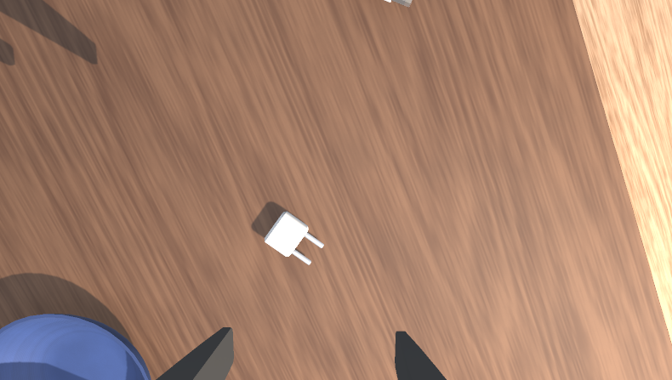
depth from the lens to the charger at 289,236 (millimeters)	265
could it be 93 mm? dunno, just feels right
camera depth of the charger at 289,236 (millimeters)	265
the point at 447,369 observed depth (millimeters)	295
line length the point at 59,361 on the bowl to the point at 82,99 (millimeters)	247
